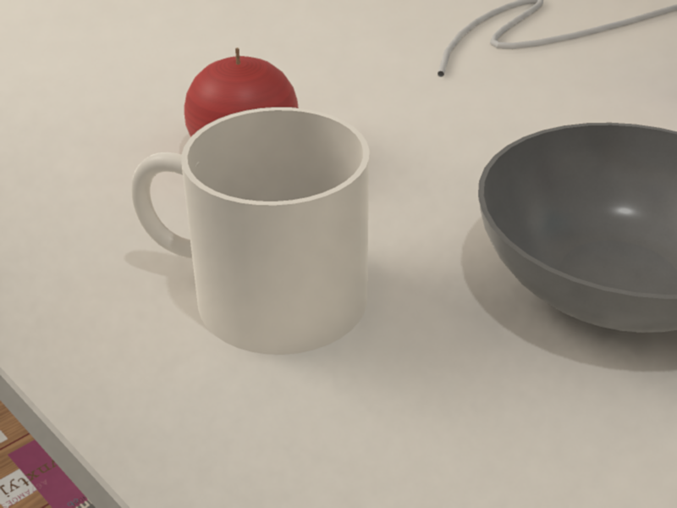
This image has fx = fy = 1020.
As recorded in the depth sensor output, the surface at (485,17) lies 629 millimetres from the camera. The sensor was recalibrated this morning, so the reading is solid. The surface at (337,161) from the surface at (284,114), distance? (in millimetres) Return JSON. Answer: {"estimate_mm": 28}
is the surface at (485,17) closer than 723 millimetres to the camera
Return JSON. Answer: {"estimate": true}
